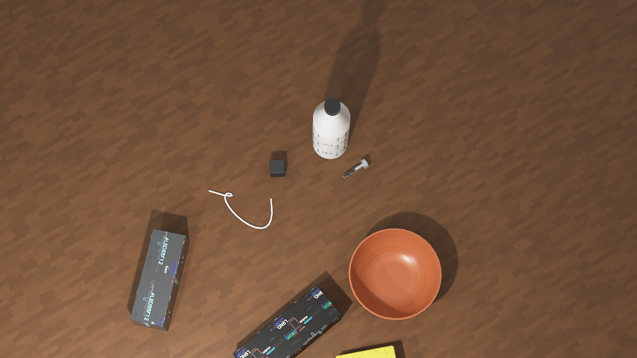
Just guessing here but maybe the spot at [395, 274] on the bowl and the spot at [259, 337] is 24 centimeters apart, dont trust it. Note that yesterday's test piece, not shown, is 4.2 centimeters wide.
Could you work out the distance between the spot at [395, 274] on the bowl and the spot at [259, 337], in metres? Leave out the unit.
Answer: 0.3
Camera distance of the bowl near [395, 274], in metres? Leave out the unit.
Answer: 2.11
